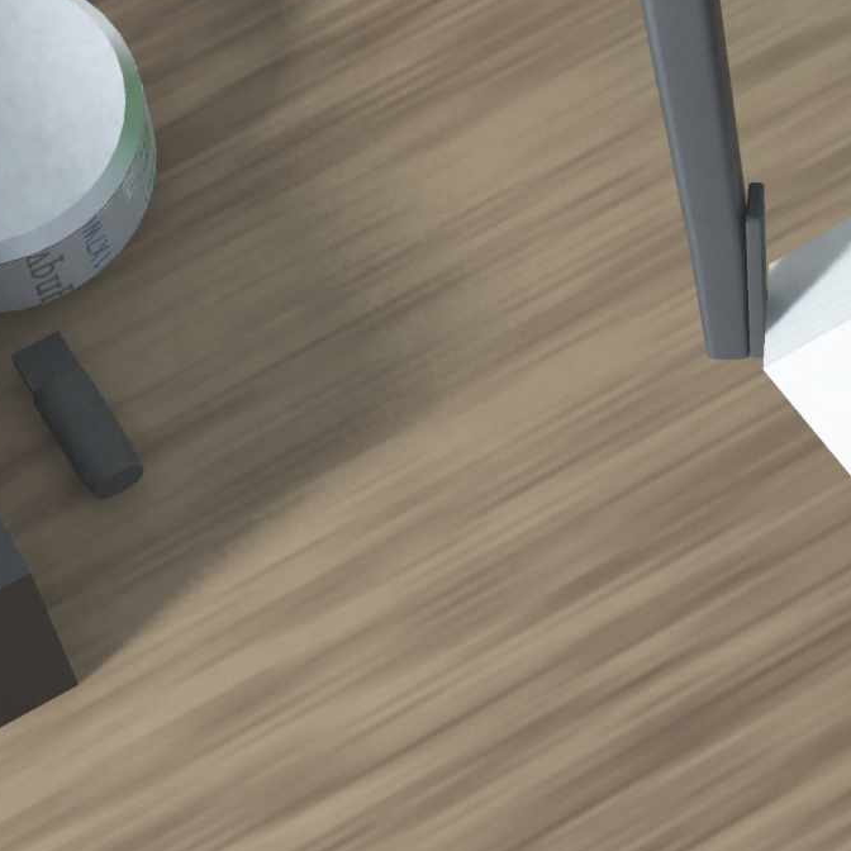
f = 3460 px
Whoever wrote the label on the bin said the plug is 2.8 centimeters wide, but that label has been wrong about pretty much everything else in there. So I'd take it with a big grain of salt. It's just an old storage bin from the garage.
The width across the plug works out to 1.5 centimeters.
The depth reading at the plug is 85.7 centimeters.
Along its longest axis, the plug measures 4.5 centimeters.
